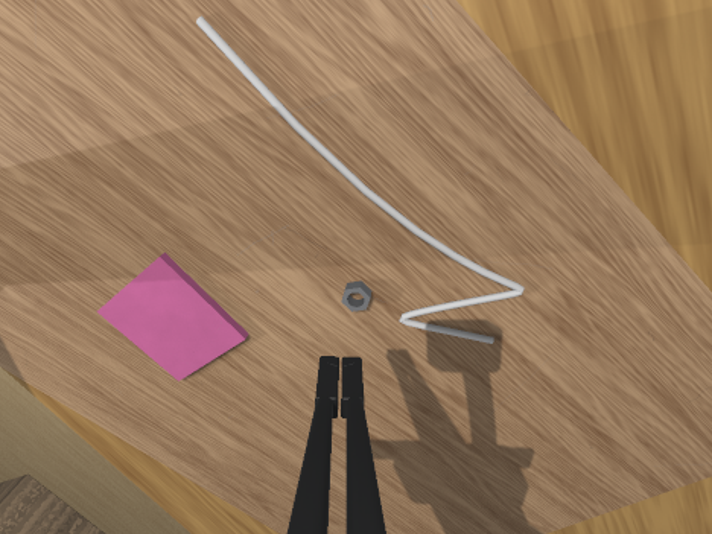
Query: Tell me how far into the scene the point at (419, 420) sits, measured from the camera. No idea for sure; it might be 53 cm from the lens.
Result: About 29 cm.
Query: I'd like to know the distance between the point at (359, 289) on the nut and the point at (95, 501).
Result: About 265 cm.
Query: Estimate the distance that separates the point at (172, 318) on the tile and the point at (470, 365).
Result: About 20 cm.
